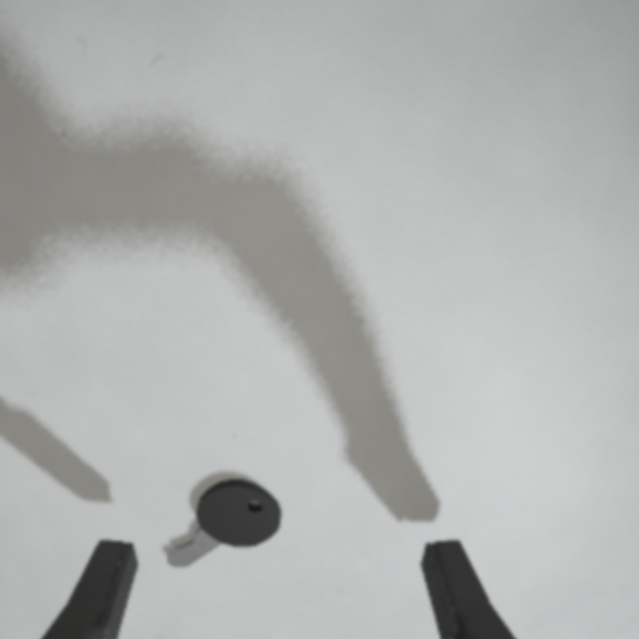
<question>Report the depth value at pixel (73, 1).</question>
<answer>Its depth is about 82 mm.</answer>
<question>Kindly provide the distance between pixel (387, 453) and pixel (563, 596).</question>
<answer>My estimate is 100 mm.</answer>
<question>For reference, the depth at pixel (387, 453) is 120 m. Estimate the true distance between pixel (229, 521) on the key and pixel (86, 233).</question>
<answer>About 82 mm.</answer>
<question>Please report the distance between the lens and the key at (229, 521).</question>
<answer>Estimated at 127 mm.</answer>
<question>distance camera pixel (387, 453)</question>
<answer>It looks closer to 123 mm, so I'd double-check that 120 m.</answer>
